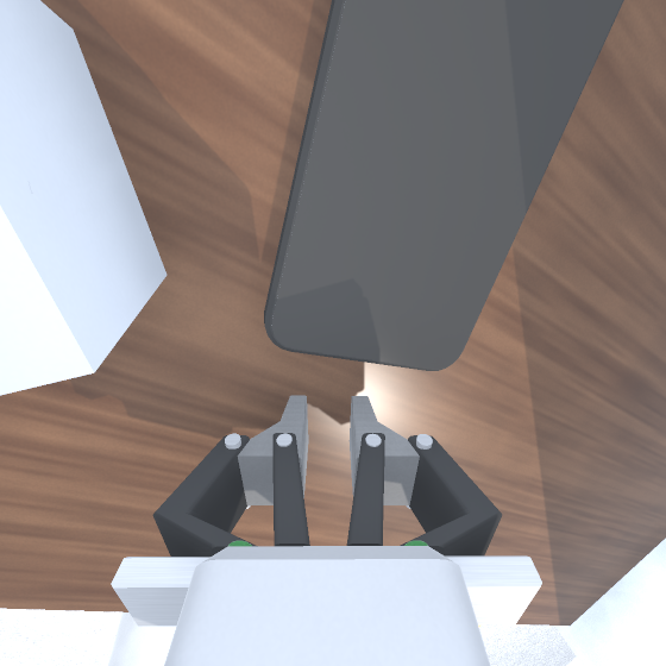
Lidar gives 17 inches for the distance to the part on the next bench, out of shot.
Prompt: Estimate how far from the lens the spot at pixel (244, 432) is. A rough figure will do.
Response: 5 inches

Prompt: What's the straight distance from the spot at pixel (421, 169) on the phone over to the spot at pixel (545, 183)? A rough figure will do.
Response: 2 inches

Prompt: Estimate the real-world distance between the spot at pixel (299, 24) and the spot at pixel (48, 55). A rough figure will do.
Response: 2 inches

